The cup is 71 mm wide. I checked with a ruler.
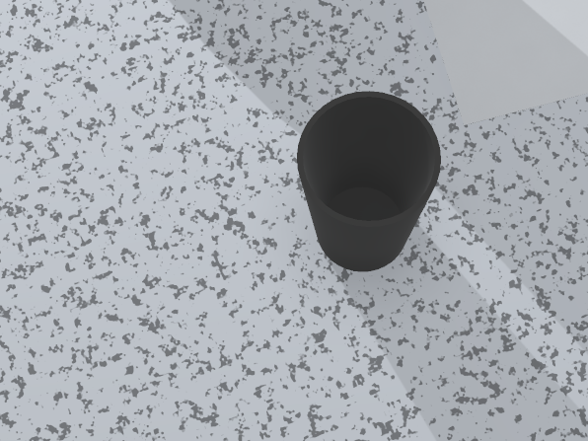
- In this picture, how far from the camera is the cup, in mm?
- It's 1211 mm away.
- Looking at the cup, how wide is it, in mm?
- 71 mm
